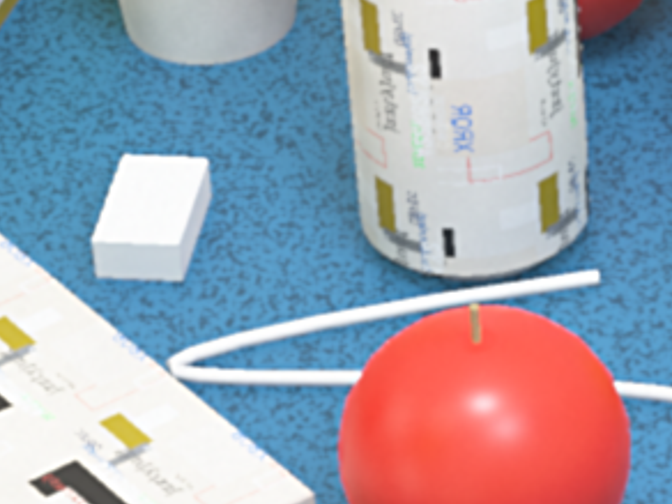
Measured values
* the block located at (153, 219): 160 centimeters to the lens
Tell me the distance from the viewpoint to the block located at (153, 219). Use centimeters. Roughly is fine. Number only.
160
